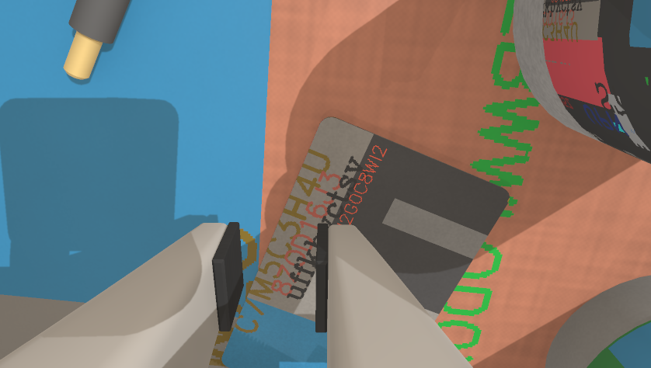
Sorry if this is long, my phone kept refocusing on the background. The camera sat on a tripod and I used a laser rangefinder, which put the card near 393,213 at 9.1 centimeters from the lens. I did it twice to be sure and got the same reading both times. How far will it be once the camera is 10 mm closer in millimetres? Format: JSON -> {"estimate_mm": 81}
